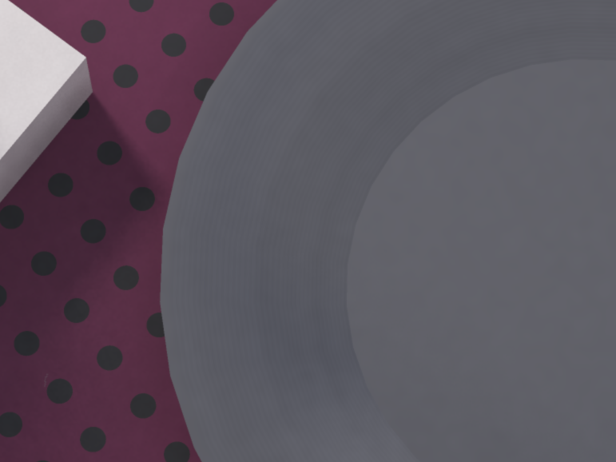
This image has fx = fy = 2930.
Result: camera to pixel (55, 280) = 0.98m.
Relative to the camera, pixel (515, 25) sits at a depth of 0.997m.
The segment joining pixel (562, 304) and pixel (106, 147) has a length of 0.163m.
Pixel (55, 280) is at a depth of 0.98m.
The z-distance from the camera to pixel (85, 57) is 0.968m.
